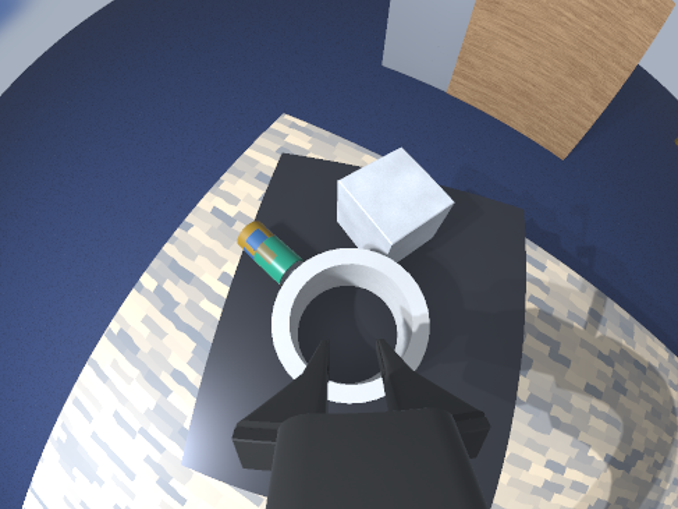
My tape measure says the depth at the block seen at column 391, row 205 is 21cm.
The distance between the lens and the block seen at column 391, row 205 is 21cm.
